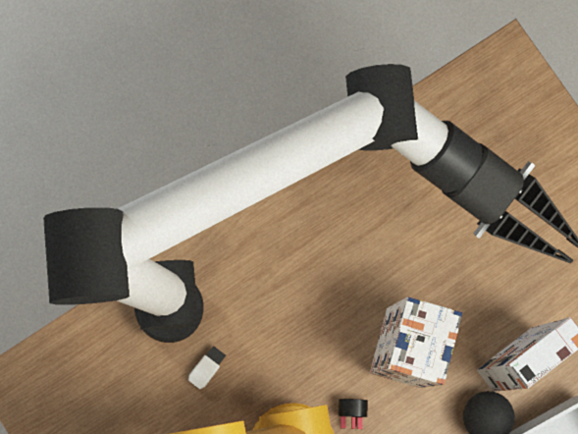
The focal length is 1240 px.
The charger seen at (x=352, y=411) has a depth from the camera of 1.592 metres.
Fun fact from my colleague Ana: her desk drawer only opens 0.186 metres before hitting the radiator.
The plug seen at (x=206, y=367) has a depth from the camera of 1.603 metres.
